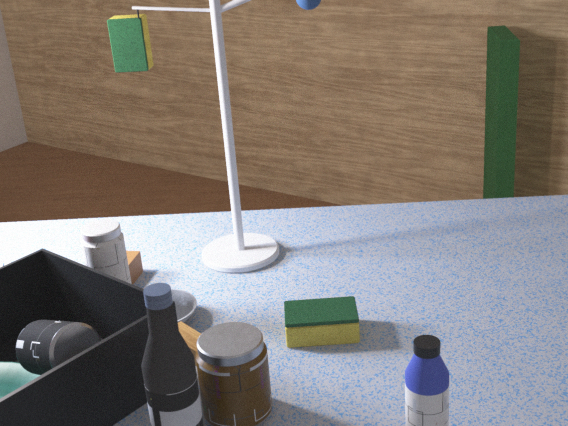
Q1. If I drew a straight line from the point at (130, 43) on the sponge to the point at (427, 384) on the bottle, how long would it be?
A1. Estimated: 0.745 meters.

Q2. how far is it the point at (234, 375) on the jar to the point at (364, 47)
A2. About 2.558 meters apart.

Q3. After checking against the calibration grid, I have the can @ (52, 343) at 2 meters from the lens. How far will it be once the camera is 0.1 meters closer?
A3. It works out to 1.9 meters.

